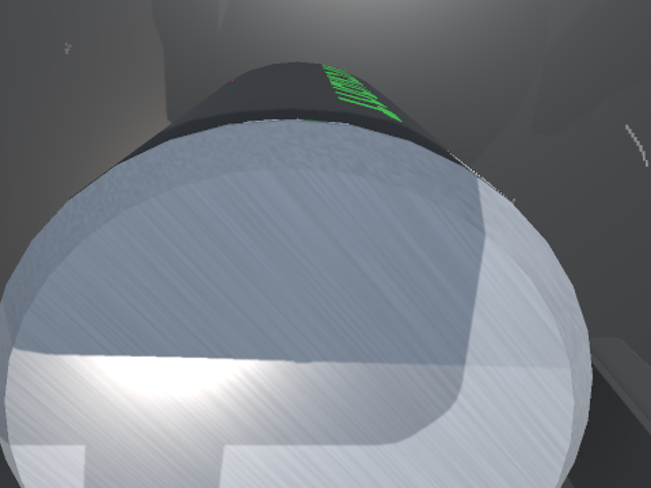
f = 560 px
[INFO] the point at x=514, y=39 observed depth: 155 mm
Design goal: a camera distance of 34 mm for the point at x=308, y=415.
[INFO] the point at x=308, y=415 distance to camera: 65 mm
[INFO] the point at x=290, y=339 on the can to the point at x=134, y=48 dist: 122 mm
